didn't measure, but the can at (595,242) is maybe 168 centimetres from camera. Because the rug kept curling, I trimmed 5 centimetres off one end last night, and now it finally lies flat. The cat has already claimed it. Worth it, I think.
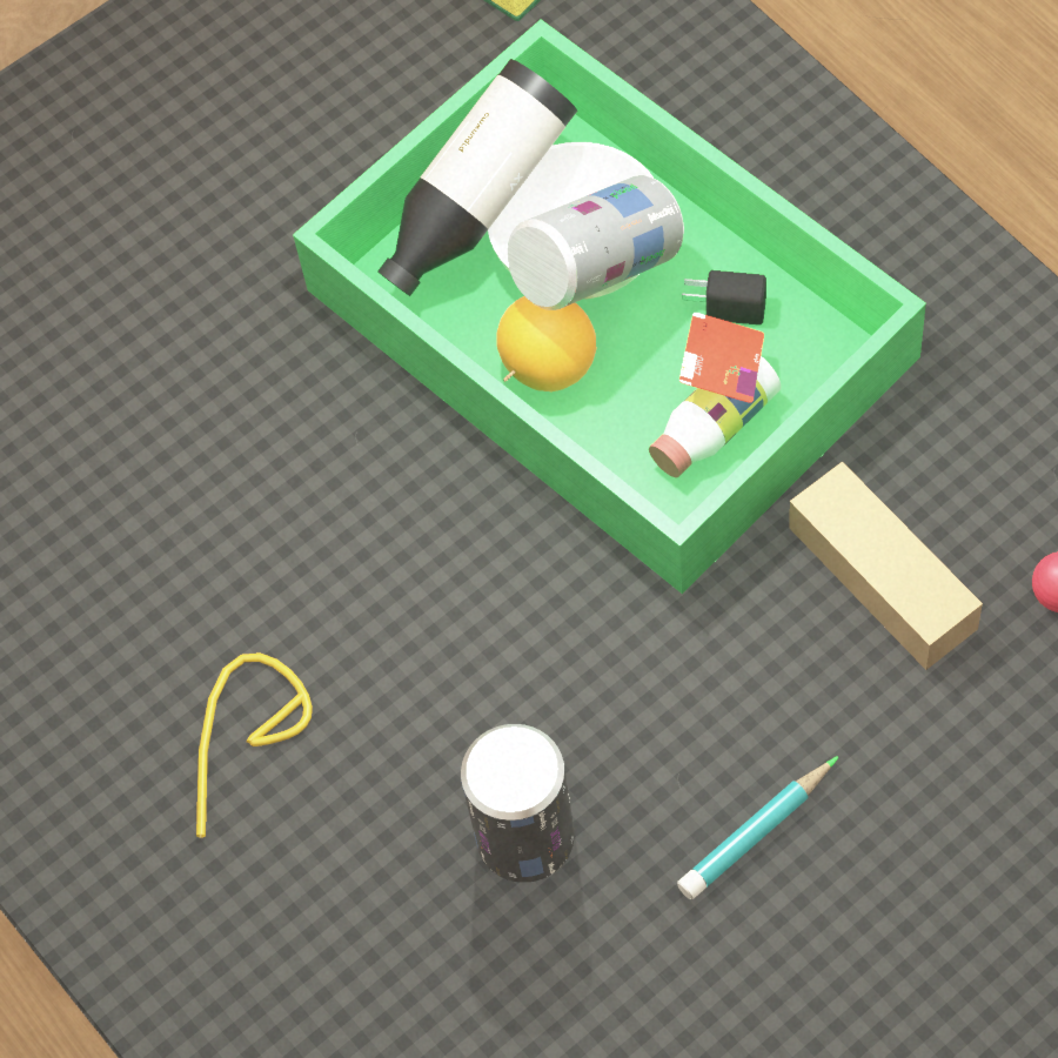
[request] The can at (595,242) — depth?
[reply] The distance between the lens and the can at (595,242) is 191 centimetres.
